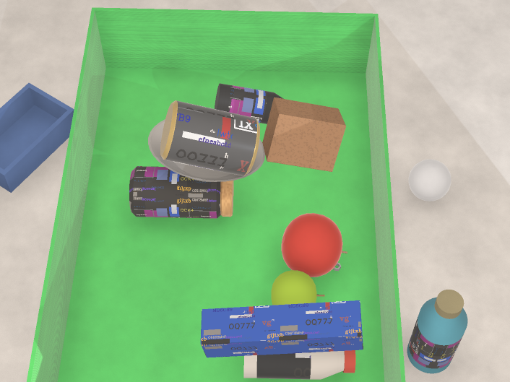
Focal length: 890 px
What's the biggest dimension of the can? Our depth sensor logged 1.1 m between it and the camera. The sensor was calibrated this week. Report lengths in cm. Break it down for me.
Distance from the camera ≈ 110.0 cm (as stated)
Edges: (163, 128), (257, 149)
Apparent size = sqrt((257 - 163)^2 + (149 - 128)^2) = 96 px
True size = distance from the camera * apparent size / focal length = 110.0 * 96 / 890 = 11.9 cm
